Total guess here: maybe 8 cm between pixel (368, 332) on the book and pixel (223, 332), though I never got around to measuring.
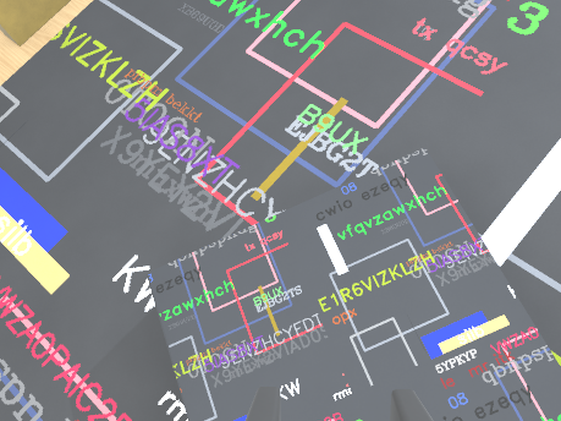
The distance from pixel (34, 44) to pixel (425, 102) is 151.5 cm.
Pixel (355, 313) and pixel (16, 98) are 26.5 cm apart.
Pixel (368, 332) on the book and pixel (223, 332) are 6.1 cm apart.
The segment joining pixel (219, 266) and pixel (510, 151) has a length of 15 cm.
